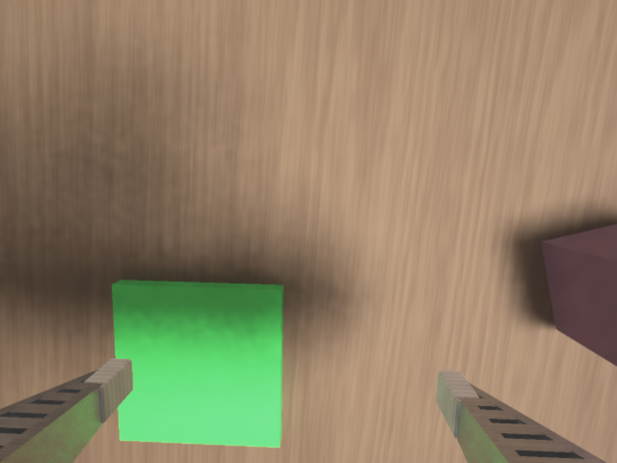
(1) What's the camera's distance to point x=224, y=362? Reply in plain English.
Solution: I'd estimate 16 cm.
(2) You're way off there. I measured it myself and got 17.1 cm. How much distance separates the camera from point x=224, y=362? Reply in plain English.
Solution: The depth is 17.1 cm.
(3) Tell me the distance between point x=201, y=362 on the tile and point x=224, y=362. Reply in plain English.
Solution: It comes to 1.1 cm.
